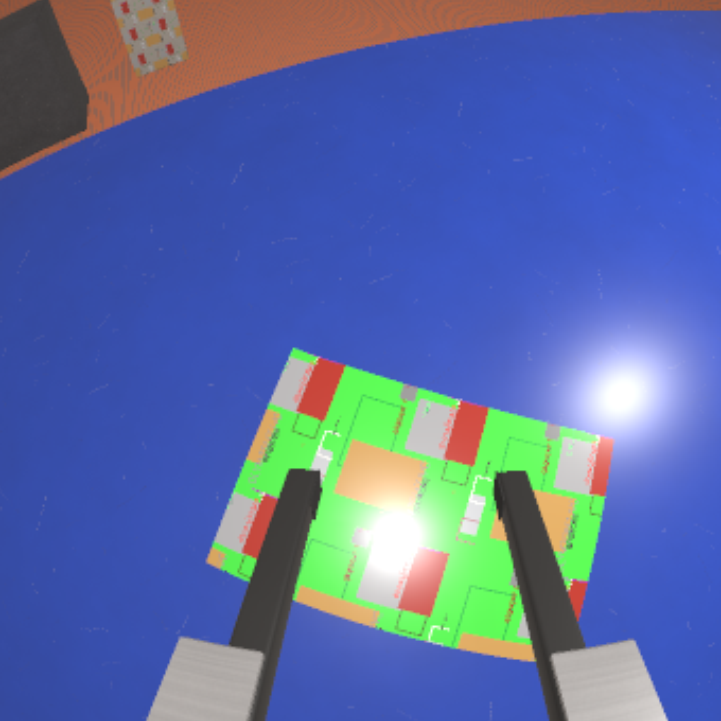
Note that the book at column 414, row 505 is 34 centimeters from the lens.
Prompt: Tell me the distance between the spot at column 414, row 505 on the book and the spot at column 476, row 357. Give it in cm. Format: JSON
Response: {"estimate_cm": 13.5}

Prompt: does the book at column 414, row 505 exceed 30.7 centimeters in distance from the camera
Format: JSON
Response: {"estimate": true}

